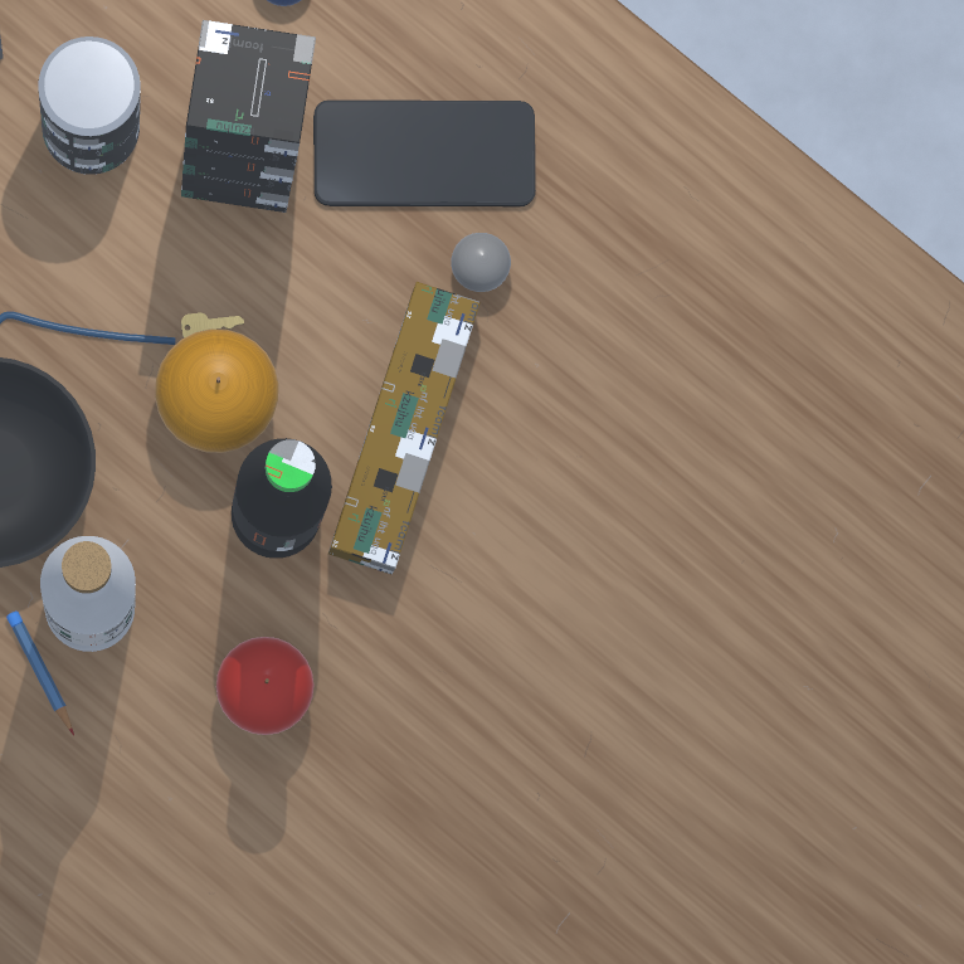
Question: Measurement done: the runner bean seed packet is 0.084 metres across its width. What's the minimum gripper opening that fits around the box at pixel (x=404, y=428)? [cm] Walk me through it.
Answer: Depth ≈ 252.5 cm
Endpoints: (372, 418), (436, 438)
Size in the image = √((436 - 372)² + (438 - 418)²) = 67 px
Focal length ≈ 3830 px
Real size = depth · size in the image / focal length = 252.5 · 67 / 3830 = 4.4 cm
